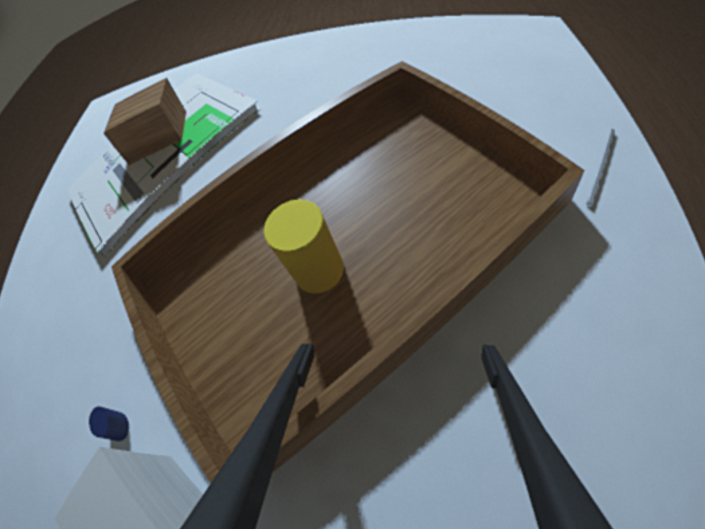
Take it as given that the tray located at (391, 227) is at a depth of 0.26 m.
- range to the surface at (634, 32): 1.775 m
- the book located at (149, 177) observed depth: 0.331 m
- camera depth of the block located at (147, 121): 0.316 m
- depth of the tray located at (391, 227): 0.26 m
